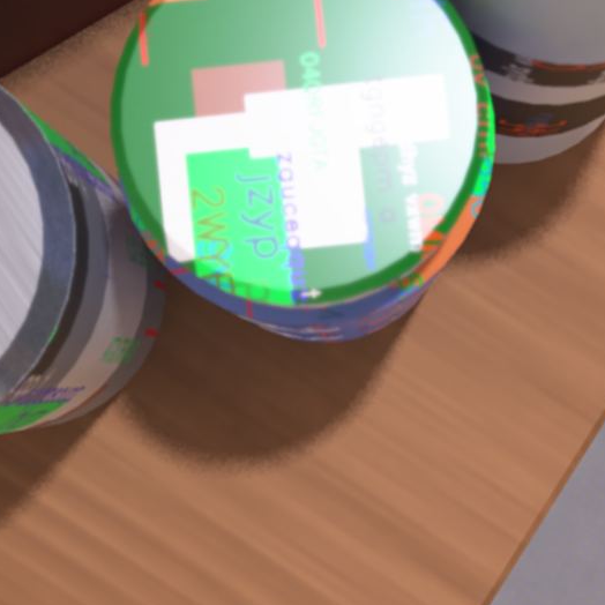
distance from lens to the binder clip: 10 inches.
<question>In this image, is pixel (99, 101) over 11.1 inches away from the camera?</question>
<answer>Yes</answer>
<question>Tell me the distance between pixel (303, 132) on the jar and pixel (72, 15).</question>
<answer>I get 5.9 inches.</answer>
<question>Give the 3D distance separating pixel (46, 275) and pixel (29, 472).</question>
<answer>approx 5.1 inches</answer>
